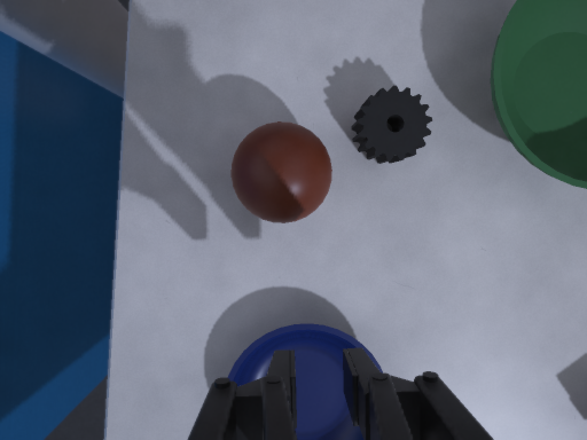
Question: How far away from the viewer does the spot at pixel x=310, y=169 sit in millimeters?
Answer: It's 173 mm away.

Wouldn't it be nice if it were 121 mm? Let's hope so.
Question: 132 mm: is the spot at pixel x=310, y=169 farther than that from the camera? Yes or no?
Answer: Yes

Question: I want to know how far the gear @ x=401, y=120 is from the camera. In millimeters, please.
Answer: 195 mm, roughly.

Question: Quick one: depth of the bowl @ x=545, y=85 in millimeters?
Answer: Estimated at 209 mm.

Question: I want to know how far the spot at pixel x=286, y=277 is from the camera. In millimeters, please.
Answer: Maybe 219 mm.

